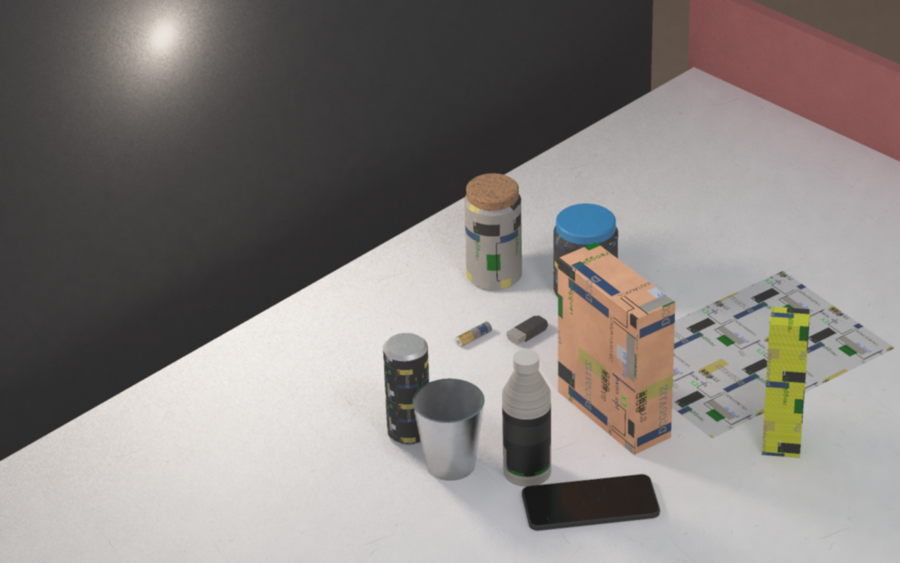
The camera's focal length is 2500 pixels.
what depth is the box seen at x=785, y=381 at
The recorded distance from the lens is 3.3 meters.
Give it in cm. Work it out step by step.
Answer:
Depth = 330.0 cm (from the question)
Answer: 330.0 cm
